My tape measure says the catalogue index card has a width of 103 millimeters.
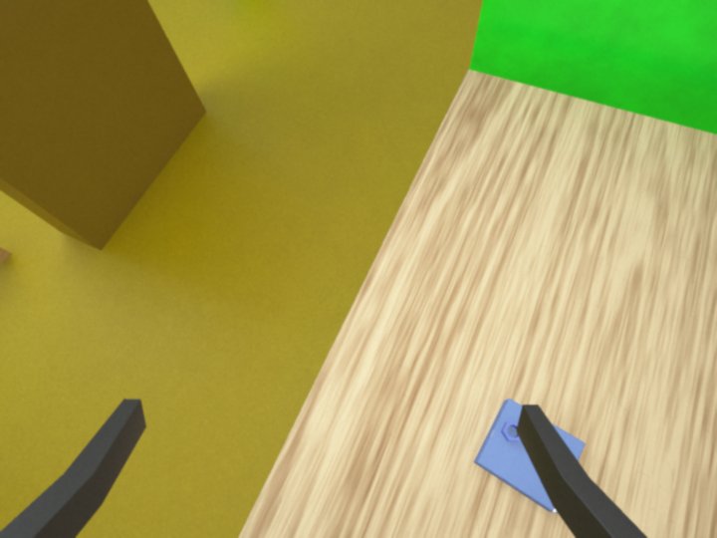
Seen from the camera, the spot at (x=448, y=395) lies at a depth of 430 millimeters.
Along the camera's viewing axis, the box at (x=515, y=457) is 382 millimeters out.
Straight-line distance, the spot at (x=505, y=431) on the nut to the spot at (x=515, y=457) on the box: 24 millimeters.
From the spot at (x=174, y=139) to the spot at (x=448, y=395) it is 1532 millimeters.
